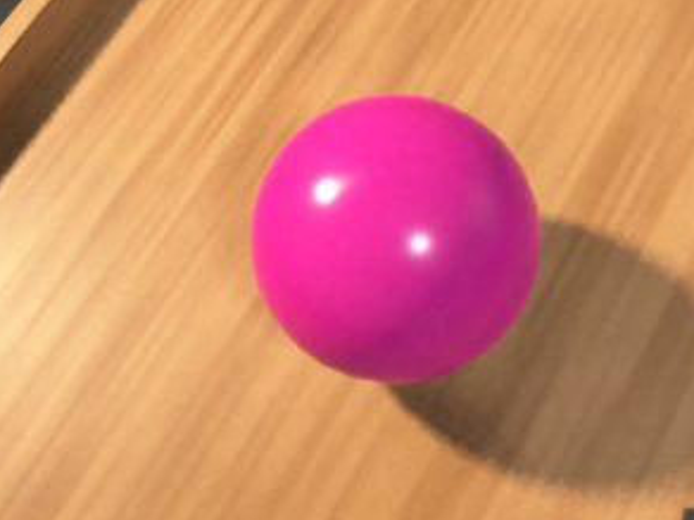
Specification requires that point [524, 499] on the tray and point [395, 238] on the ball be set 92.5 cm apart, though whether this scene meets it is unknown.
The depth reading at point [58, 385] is 19.2 cm.
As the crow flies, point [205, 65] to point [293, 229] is 9 cm.
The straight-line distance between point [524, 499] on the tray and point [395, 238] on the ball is 6.3 cm.
